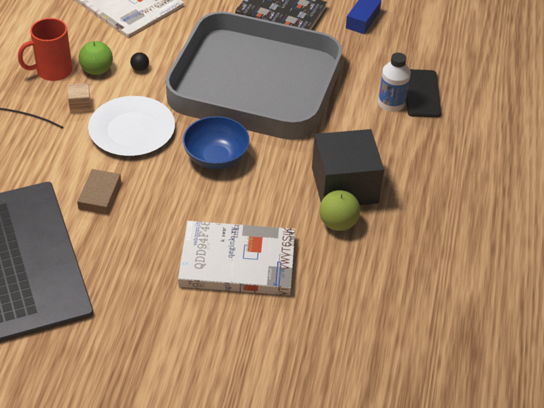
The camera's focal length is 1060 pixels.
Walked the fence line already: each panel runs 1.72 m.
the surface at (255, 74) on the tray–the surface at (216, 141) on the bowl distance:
0.22 m
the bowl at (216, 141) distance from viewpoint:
2.08 m
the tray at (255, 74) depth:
2.22 m
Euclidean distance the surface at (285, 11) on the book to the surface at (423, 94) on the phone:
0.38 m
